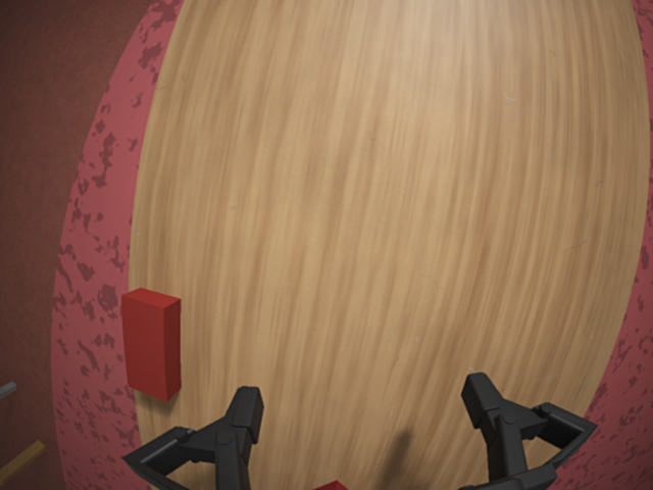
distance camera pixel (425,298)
approximately 13.4 centimetres

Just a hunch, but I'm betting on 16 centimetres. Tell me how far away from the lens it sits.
approximately 13.4 centimetres

